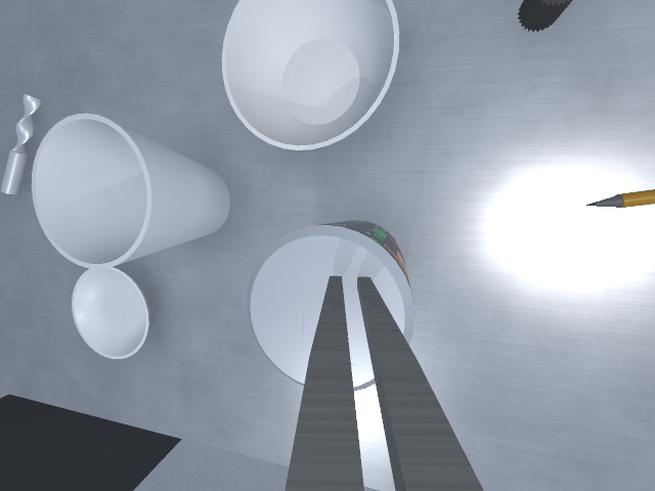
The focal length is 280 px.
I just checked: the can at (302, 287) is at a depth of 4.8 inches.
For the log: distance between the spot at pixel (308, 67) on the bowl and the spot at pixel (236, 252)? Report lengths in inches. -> Around 6.6 inches.
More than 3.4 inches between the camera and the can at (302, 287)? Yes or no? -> Yes.
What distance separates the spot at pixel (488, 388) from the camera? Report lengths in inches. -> Around 8.6 inches.
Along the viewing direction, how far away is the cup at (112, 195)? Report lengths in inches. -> Around 8.5 inches.
